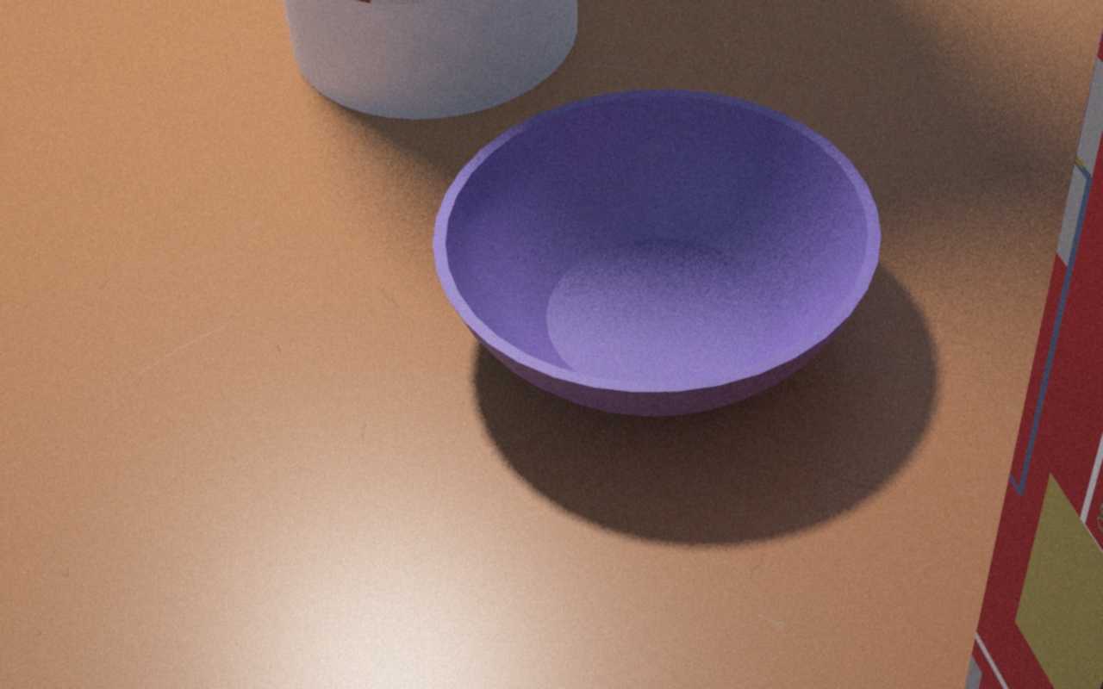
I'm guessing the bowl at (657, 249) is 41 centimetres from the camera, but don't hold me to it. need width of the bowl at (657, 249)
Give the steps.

Distance from the camera ≈ 40.0 cm
Endpoints: (433, 252), (878, 252)
Apparent size = 878 - 433 = 445 px
Focal length ≈ 1700 px
Physical size = distance from the camera · apparent size / focal length = 40.0 · 445 / 1700 = 10.5 cm
